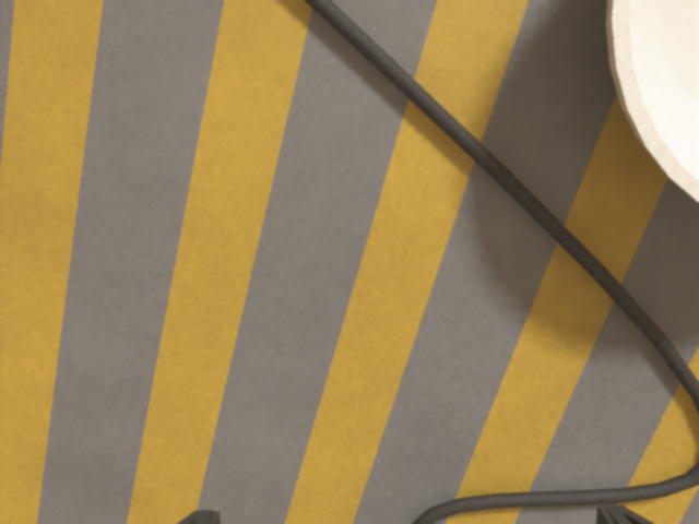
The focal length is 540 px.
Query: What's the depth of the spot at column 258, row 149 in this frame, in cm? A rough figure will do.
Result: 14 cm
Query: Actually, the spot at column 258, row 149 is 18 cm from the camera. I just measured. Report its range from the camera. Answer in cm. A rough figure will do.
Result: 18 cm
